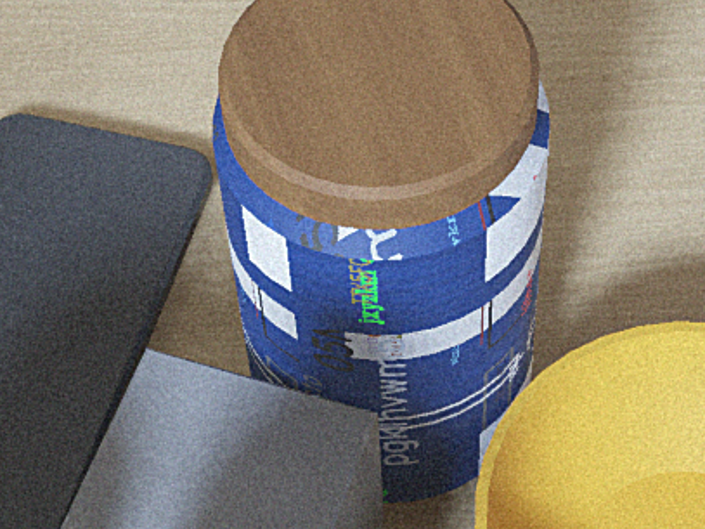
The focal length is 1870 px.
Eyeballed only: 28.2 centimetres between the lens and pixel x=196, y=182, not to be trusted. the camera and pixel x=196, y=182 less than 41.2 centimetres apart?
Nope

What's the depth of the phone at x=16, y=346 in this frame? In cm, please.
54

